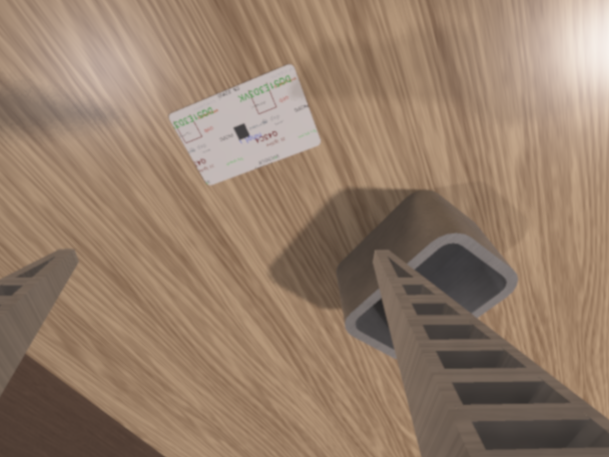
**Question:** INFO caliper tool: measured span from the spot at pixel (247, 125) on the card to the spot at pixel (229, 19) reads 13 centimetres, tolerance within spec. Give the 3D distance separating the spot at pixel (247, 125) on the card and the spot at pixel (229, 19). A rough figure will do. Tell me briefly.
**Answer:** The stated value is 13 centimetres.

